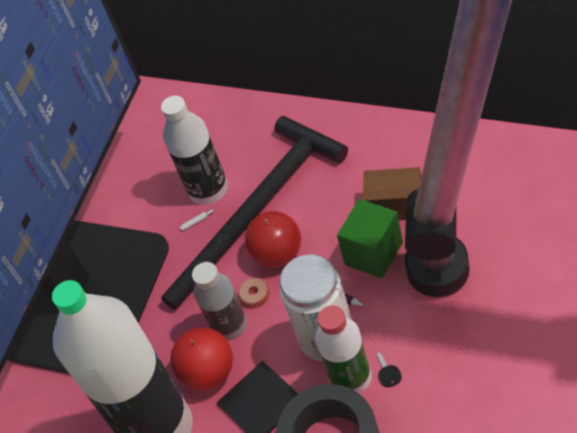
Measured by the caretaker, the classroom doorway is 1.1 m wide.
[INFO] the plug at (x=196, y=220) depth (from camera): 1.5 m
